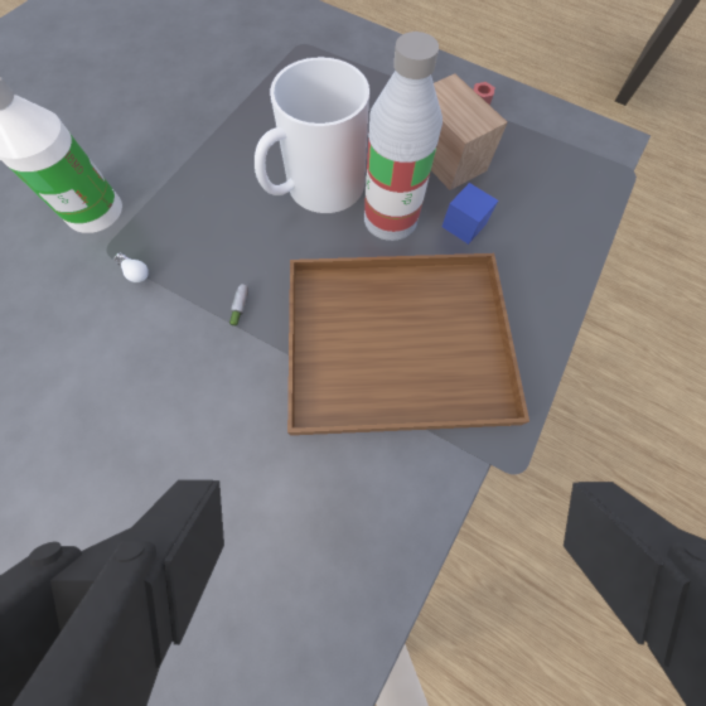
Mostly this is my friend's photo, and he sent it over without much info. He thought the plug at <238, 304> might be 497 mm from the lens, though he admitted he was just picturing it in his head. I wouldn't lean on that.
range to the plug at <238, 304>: 373 mm
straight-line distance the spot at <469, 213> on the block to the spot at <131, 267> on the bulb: 343 mm
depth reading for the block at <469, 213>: 385 mm
